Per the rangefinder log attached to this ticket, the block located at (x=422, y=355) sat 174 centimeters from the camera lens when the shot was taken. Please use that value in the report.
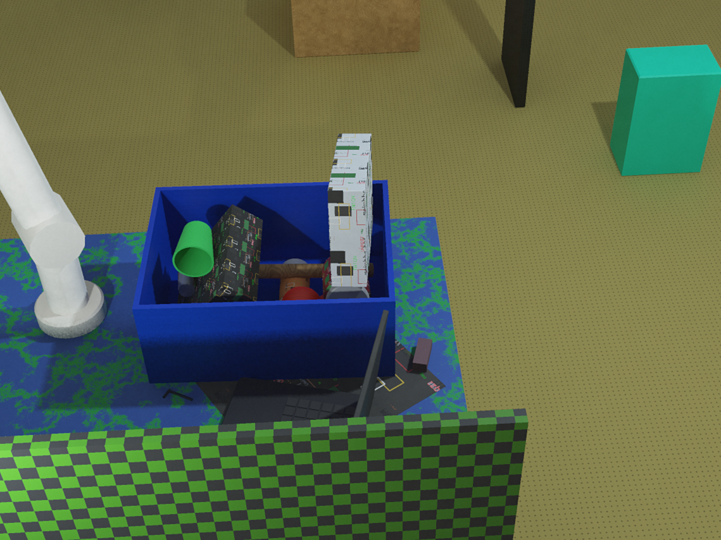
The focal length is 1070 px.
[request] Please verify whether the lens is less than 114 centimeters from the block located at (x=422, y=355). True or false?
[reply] false
